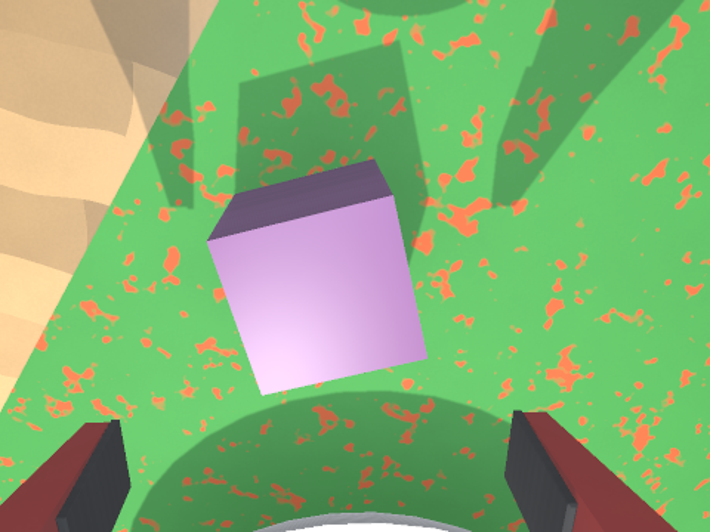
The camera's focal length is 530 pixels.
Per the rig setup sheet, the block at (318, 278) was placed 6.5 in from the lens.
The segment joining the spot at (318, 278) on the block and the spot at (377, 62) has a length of 3.4 in.
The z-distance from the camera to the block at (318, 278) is 6.5 in.
